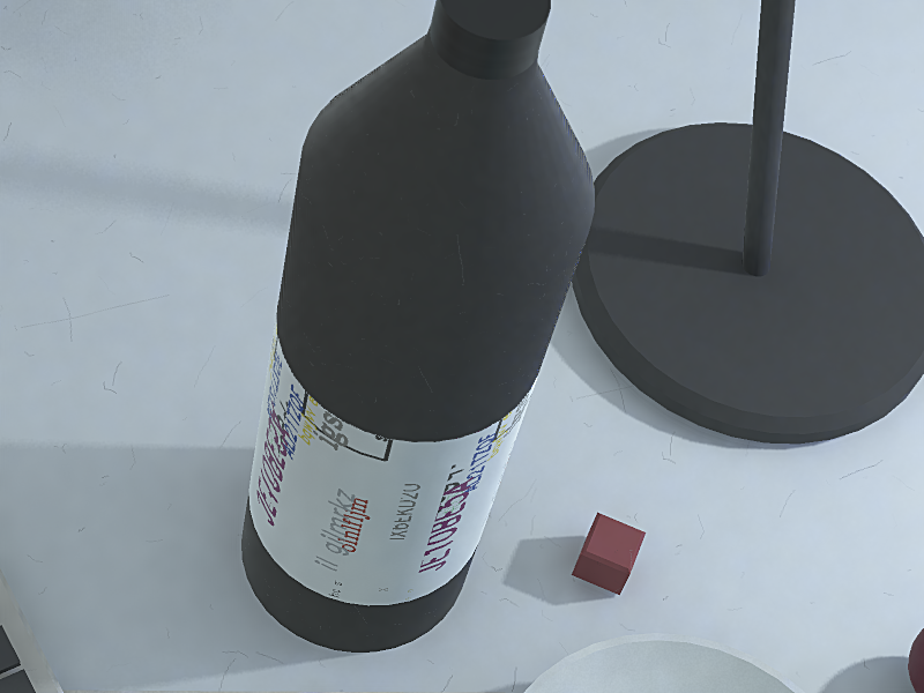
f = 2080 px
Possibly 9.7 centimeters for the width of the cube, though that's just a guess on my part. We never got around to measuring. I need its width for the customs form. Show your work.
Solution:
Depth ≈ 79.7 cm
Opposite edges: (584, 543), (634, 564)
Apparent size = √((634 - 584)² + (564 - 543)²) = 54 px
Actual size = depth · apparent size / focal length = 79.7 · 54 / 2080 = 2.1 cm
